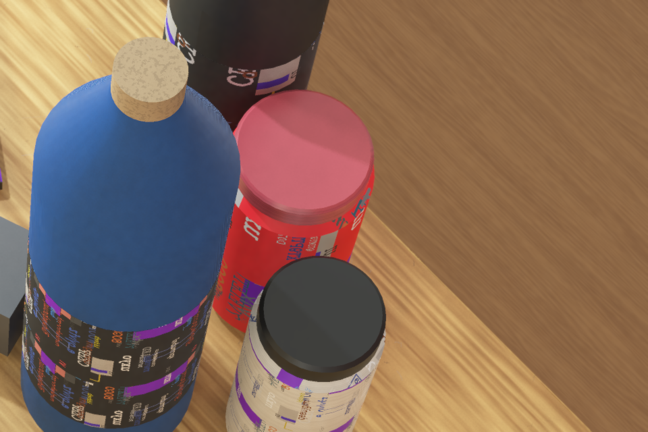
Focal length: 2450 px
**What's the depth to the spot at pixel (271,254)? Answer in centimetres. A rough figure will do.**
Approx. 118 centimeters

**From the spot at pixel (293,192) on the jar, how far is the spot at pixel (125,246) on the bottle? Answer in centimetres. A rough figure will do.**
Approx. 15 centimeters

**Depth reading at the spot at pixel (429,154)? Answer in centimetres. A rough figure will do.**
Approx. 239 centimeters

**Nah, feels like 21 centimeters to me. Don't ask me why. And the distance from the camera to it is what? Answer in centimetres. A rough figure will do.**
Approx. 239 centimeters

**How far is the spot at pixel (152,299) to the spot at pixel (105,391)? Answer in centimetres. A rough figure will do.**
Approx. 10 centimeters

